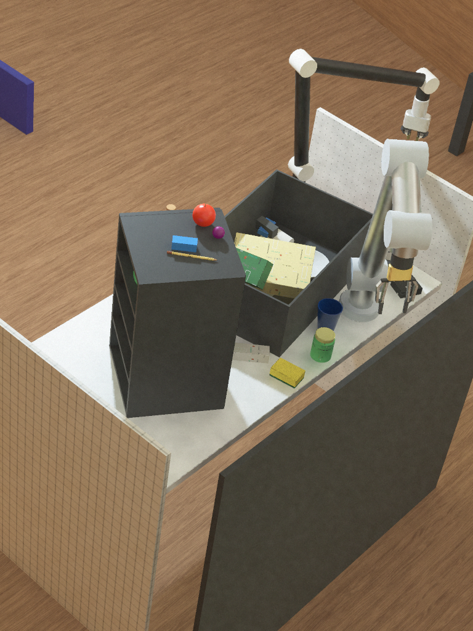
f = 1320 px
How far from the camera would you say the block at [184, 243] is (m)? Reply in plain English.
That's 3.73 m.
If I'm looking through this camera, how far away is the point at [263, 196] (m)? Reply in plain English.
That's 4.63 m.
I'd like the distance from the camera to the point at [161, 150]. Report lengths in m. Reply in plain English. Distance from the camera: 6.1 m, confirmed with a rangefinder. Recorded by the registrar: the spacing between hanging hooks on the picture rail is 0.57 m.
You said it's 6.1 m.
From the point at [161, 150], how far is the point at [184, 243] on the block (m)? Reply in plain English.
2.72 m
